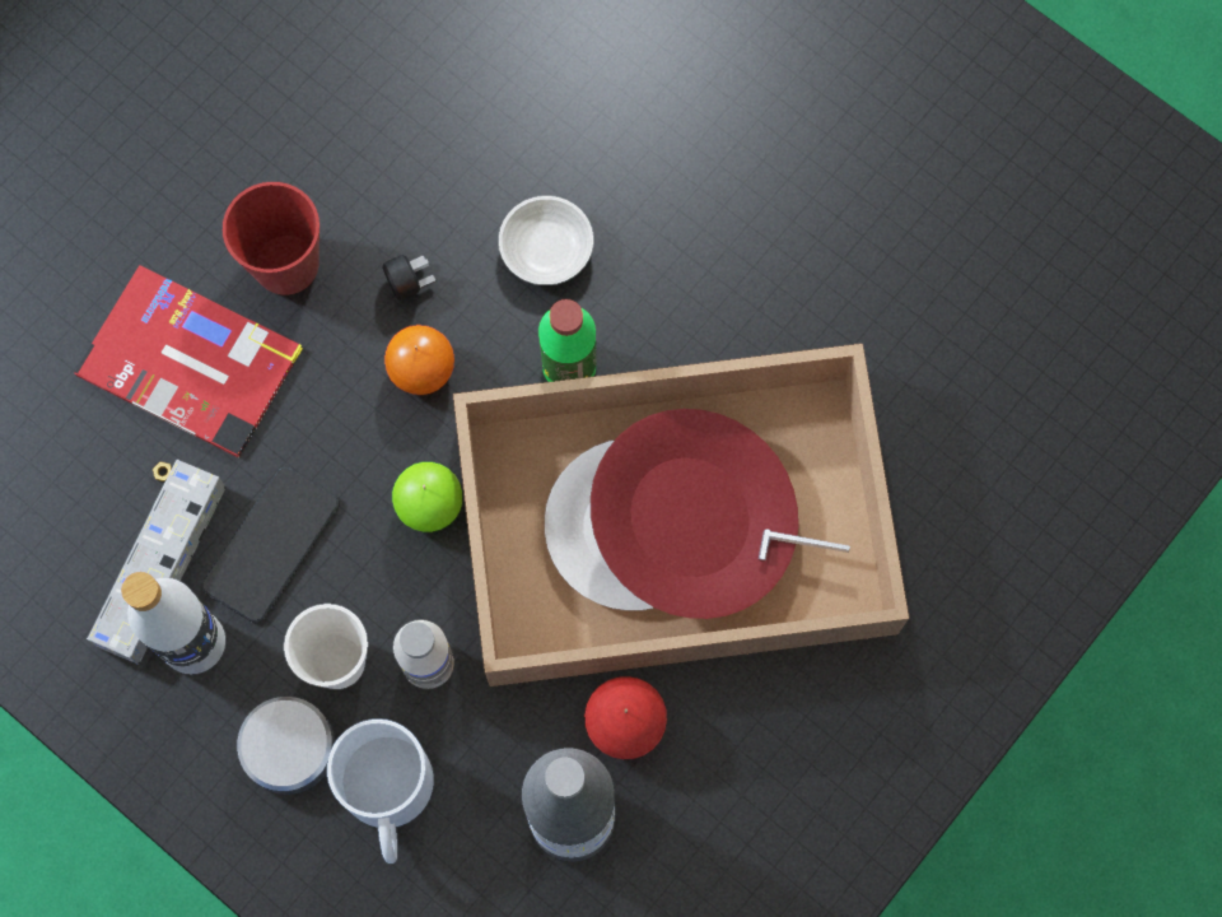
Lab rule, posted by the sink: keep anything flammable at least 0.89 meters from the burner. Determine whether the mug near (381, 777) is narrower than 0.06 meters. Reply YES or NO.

NO

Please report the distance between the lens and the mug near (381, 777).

approximately 1.94 meters

